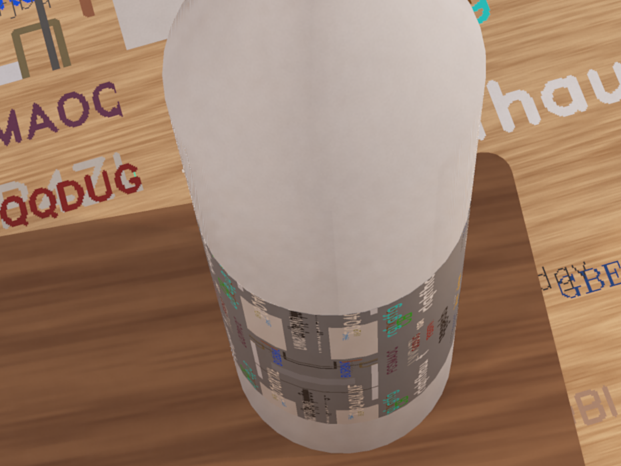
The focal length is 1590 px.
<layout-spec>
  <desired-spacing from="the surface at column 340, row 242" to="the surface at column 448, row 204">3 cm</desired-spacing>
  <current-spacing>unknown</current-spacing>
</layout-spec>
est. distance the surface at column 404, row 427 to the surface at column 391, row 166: 23 cm
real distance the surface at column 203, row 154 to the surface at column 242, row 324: 12 cm
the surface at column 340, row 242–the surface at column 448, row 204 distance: 4 cm
